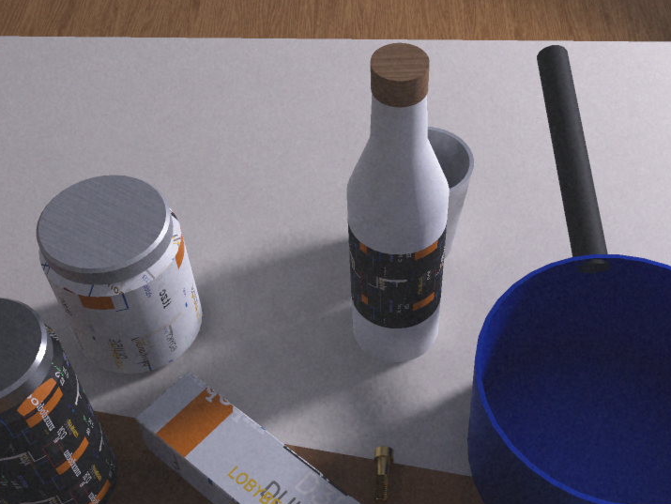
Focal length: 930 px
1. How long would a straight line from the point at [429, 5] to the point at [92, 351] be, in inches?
66.1 inches
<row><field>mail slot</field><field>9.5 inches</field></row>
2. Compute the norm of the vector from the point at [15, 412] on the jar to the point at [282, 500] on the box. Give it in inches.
6.1 inches
